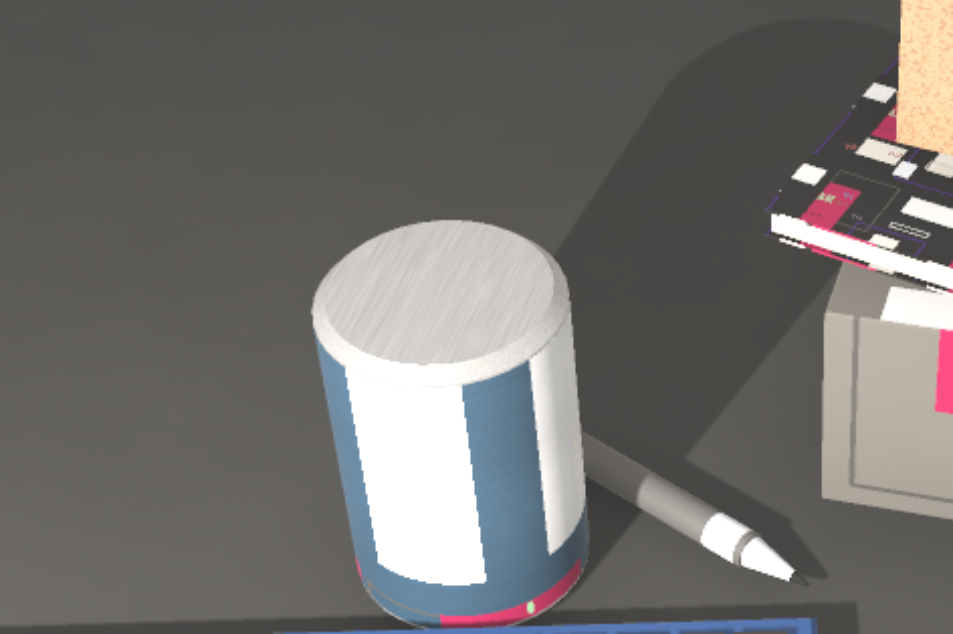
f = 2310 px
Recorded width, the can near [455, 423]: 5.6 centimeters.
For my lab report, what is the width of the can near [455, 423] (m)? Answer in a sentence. The true width of the can near [455, 423] is 0.056 m.
